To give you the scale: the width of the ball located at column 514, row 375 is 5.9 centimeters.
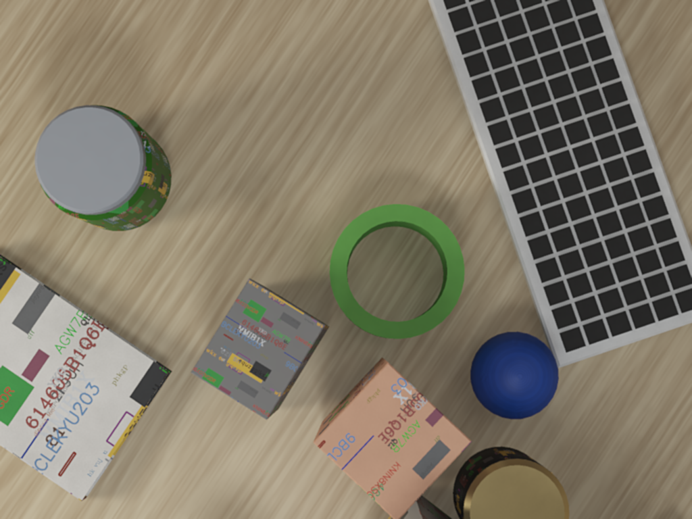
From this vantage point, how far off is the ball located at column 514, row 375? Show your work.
Actual size = 5.9 cm (your figure)
Edge pixels: (470, 375), (558, 375)
Size in pixels = 558 − 470 = 88 px
Focal length ≈ 1280 px
Distance = focal length × actual size ÷ size in pixels = 1280 × 5.9 ÷ 88 = 85.8 cm
